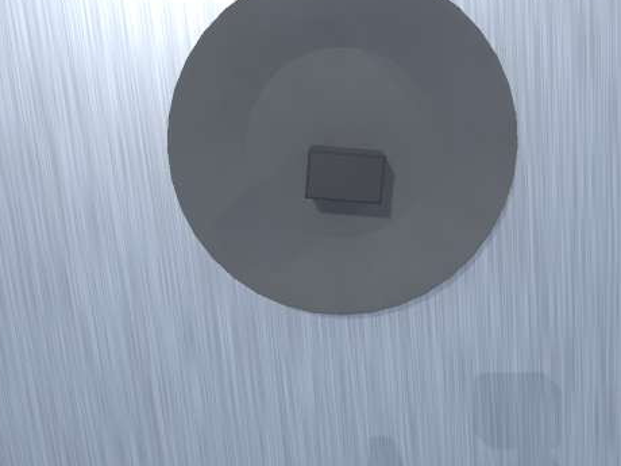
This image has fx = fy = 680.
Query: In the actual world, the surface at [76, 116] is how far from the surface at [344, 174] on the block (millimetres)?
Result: 161
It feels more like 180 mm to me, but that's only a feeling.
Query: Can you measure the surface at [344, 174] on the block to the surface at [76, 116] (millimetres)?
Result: 161
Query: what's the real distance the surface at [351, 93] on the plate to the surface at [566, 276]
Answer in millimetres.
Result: 166
